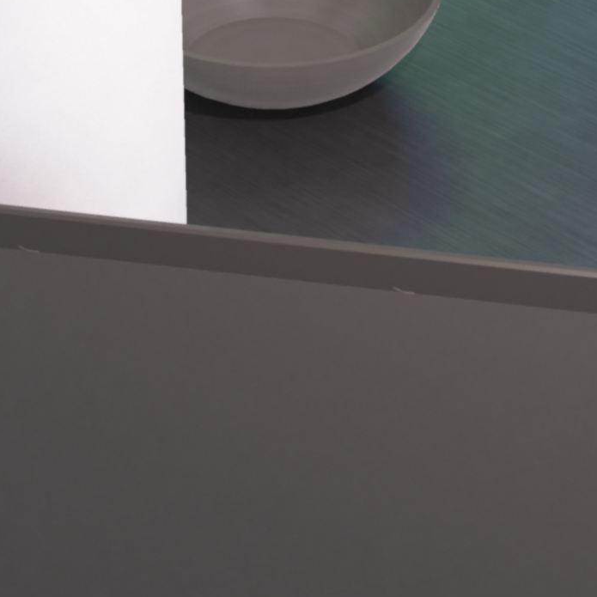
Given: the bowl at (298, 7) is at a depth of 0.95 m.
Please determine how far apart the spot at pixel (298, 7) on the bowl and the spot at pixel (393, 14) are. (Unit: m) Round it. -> 0.04 m
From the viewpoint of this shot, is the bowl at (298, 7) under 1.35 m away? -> Yes
